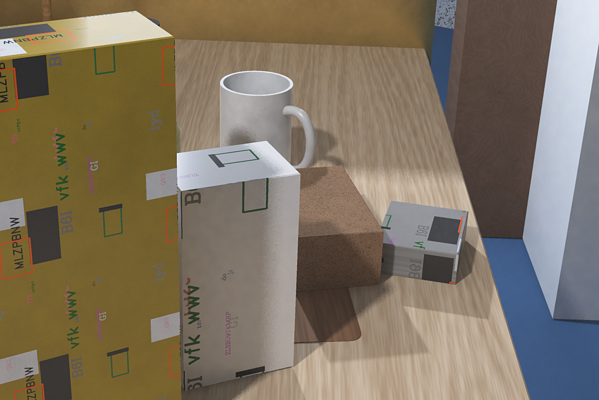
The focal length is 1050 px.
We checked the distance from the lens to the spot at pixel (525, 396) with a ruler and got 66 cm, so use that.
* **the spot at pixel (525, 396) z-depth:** 66 cm
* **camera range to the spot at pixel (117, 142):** 50.9 cm
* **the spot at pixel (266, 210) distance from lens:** 61.9 cm
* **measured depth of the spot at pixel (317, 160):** 97.6 cm
